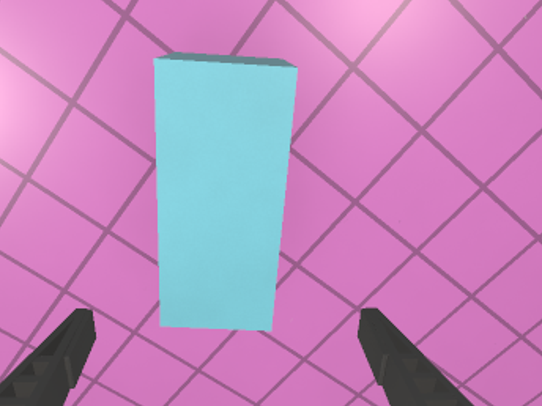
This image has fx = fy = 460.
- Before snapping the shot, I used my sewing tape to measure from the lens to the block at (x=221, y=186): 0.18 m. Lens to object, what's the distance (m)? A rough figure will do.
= 0.18
